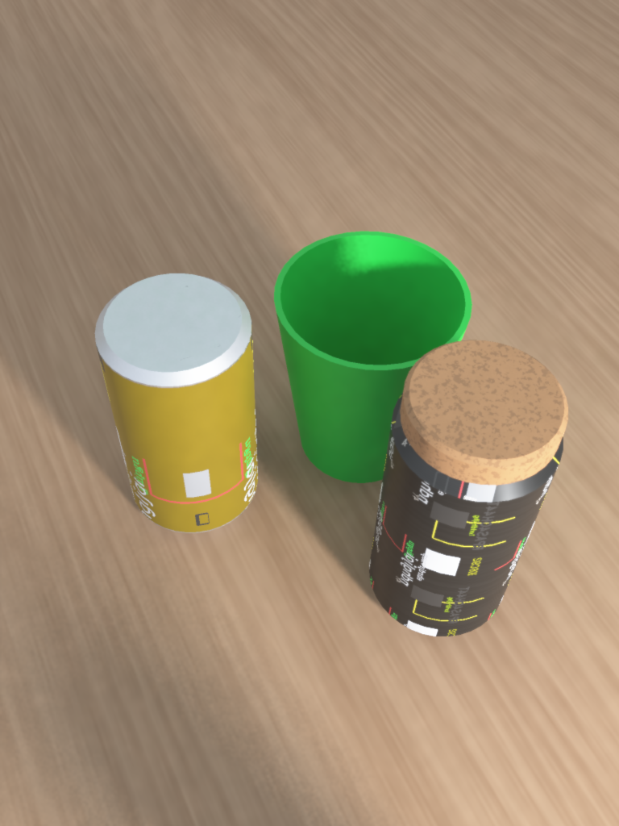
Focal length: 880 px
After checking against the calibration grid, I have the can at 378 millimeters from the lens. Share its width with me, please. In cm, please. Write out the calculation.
Distance from the camera ≈ 37.8 cm (from the question)
Opposite edges: (111, 406), (254, 400)
Apparent span = √((254 − 111)² + (406 − 400)²) = 143 px
Physical span = distance from the camera × apparent span ÷ focal length = 37.8 × 143 ÷ 880 = 6.1 cm
